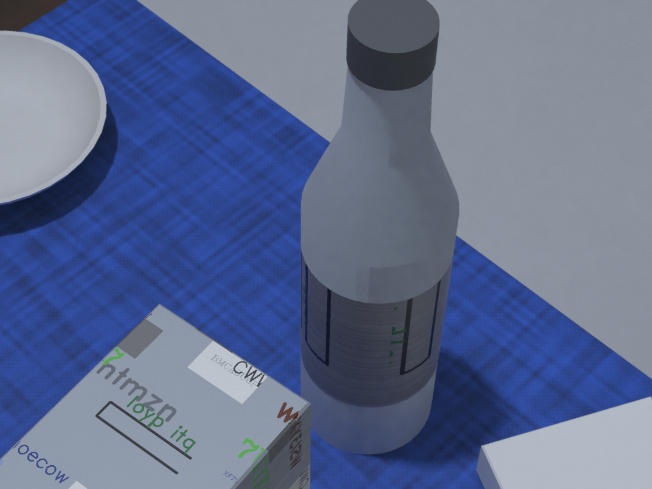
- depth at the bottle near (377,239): 50 cm
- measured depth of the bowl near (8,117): 73 cm
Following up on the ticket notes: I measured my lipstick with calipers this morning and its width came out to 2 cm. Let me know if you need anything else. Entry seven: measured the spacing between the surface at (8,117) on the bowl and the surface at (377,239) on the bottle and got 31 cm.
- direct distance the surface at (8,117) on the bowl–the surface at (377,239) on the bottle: 31 cm
